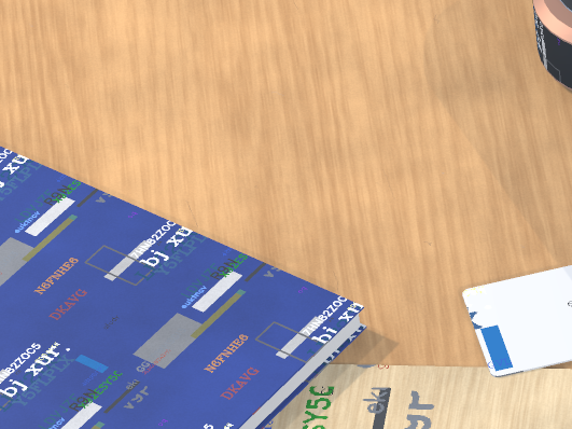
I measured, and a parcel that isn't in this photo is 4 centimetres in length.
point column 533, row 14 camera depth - 193 centimetres
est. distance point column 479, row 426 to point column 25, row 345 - 19 centimetres
